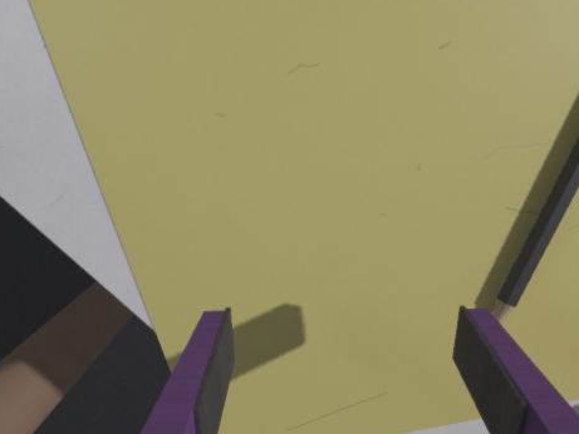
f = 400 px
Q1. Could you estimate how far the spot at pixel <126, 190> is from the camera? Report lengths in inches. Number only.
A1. 5.7

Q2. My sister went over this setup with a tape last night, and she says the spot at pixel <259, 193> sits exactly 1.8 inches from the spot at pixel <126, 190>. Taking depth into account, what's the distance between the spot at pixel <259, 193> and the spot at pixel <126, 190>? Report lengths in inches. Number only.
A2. 1.8

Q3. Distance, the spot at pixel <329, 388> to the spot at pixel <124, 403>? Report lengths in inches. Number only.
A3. 41.9

